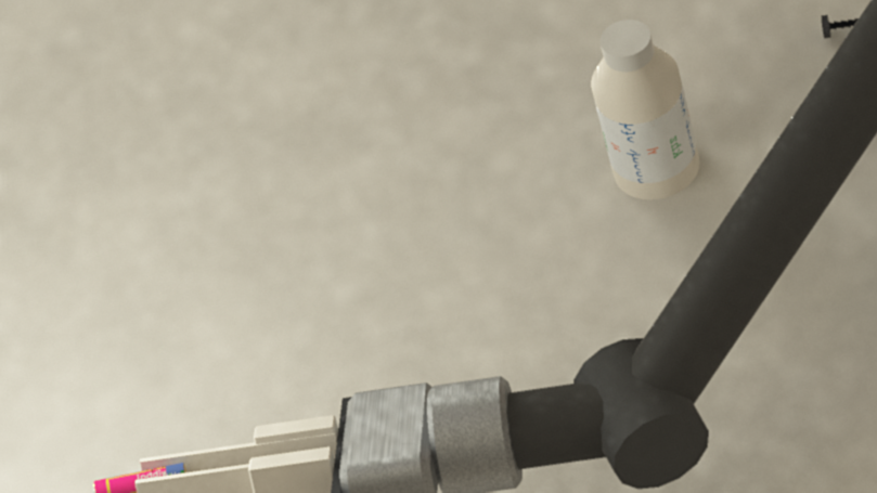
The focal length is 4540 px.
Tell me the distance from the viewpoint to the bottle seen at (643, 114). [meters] Approximately 2.66 m
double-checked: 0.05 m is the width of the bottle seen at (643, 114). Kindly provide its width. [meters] 0.05 m
